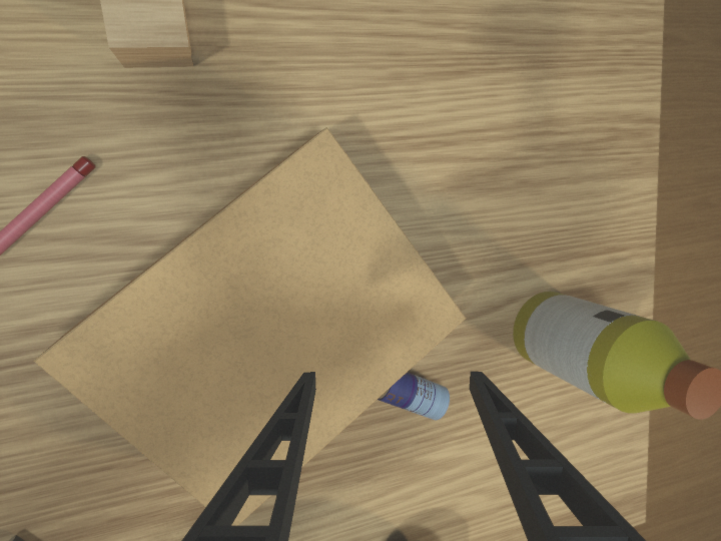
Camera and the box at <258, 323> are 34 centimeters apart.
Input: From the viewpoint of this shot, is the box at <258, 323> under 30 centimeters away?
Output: nope
